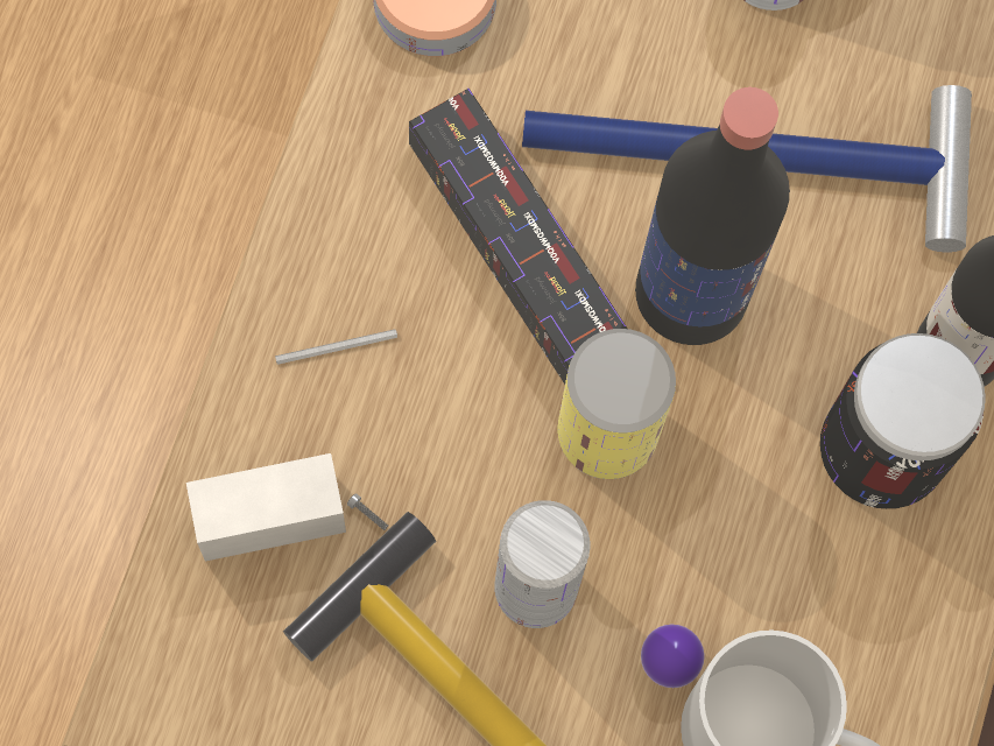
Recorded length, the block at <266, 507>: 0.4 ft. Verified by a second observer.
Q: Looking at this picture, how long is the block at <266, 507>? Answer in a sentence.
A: It's 0.4 ft long.
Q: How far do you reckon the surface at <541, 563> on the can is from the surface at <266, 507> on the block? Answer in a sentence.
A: I get 0.8 ft.
